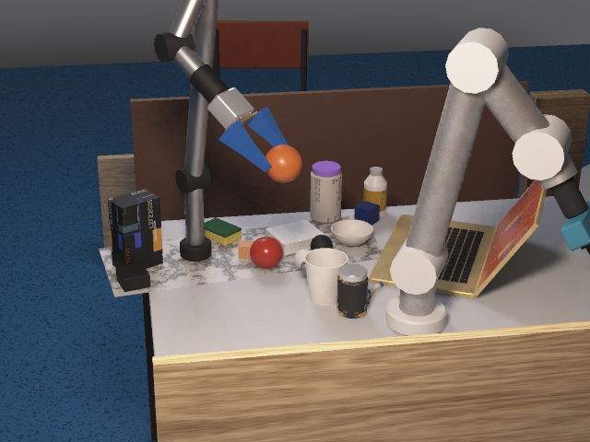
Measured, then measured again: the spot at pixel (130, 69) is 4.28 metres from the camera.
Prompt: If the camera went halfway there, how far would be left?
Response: 2.14 metres

